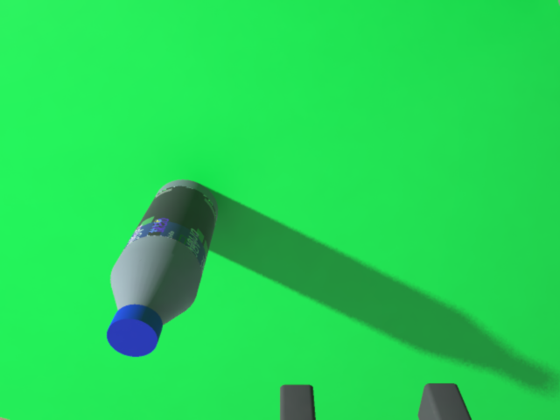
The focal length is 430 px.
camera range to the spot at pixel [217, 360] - 50 cm
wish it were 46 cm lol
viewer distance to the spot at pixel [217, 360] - 50 cm
